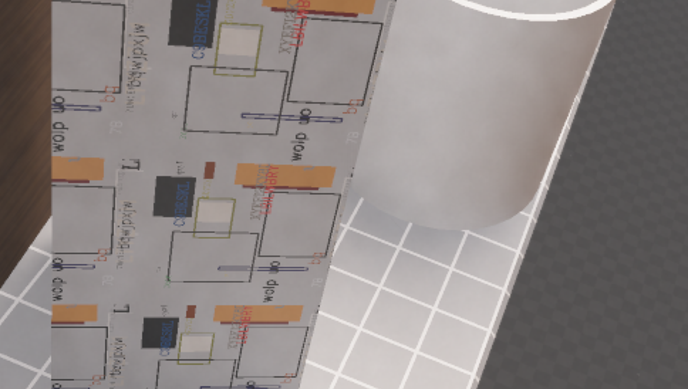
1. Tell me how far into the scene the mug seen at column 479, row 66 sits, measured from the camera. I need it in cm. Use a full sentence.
The camera sees the mug seen at column 479, row 66 at a depth of 36.2 centimeters.
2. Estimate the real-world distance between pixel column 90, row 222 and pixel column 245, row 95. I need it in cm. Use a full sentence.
The segment joining pixel column 90, row 222 and pixel column 245, row 95 has a length of 5.4 centimeters.
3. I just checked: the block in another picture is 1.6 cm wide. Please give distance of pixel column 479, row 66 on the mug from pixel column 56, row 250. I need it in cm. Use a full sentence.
In the real scene, pixel column 479, row 66 on the mug and pixel column 56, row 250 are separated by 14.4 centimeters, point to point.
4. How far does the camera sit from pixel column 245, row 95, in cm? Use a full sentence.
Measured from the camera, pixel column 245, row 95 is 26.1 centimeters away.
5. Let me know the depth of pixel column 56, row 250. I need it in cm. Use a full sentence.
Pixel column 56, row 250 has a depth from the camera of 29.1 centimeters.
